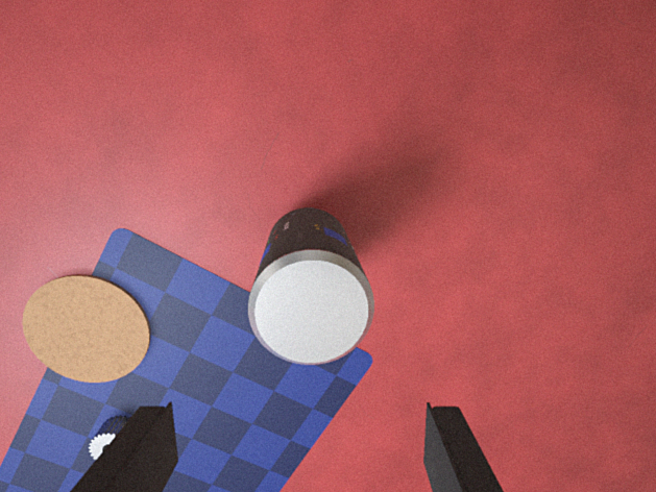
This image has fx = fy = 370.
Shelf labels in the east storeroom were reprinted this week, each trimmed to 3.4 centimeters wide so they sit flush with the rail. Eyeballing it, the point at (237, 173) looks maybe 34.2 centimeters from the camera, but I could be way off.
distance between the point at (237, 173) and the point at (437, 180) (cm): 15.9
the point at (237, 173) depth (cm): 28.3
